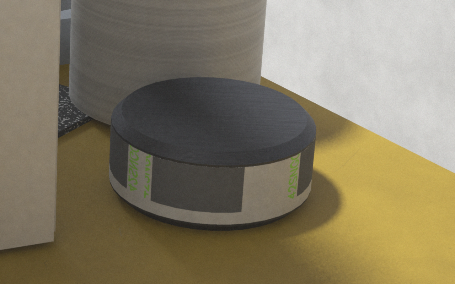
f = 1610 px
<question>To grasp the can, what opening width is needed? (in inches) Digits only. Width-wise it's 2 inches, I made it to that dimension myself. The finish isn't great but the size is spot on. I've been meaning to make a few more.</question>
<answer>2</answer>
